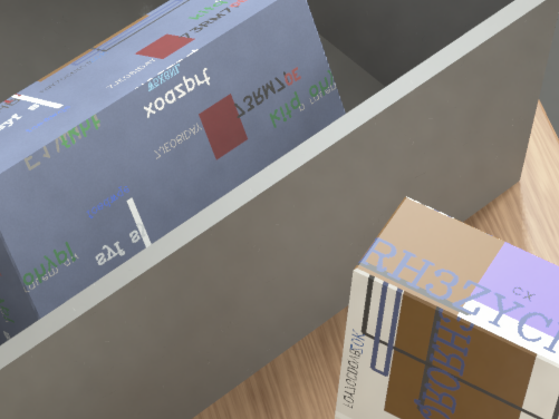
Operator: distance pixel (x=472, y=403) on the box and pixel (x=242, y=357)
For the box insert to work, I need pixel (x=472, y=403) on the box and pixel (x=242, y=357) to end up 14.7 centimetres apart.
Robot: Approximately 17.1 centimetres.
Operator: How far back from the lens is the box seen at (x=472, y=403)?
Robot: Around 60.7 centimetres.
